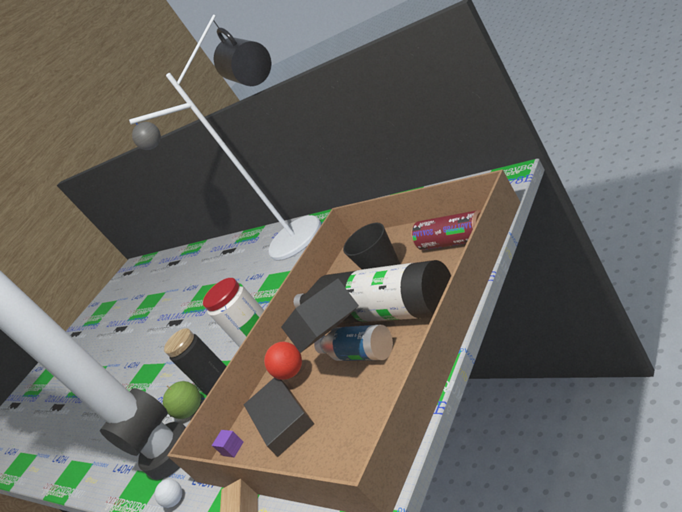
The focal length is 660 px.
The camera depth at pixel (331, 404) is 1019 mm.
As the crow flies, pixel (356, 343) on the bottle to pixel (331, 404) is 102 mm.
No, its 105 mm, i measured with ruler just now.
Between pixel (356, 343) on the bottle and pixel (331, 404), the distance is 105 mm.
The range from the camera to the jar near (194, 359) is 1221 mm.
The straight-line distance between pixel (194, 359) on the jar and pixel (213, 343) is 207 mm.
